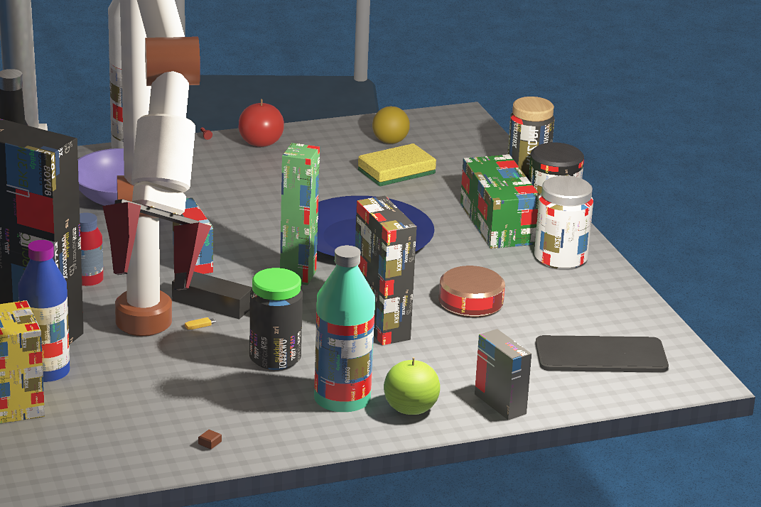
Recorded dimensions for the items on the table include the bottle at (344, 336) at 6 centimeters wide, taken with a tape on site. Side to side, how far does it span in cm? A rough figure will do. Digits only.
6
